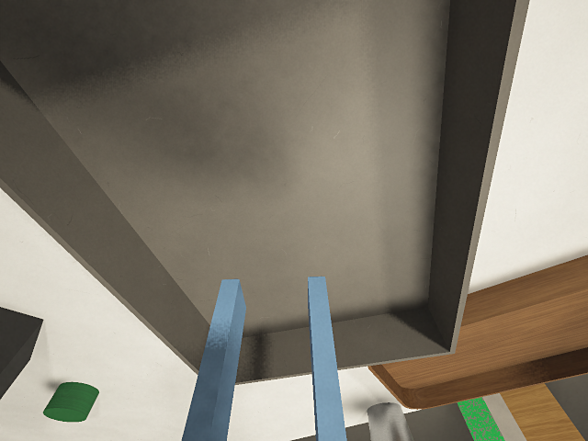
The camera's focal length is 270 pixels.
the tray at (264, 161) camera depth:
14.1 cm
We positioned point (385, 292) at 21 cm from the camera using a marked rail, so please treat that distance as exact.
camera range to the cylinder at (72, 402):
28 cm
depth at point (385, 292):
21 cm
